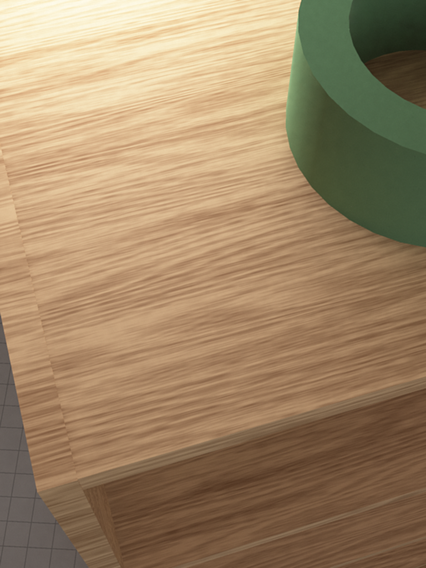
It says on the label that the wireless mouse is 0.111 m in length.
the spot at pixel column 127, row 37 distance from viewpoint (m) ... 0.331
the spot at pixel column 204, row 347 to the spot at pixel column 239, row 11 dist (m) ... 0.151
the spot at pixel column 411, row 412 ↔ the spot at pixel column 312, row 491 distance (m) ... 0.071
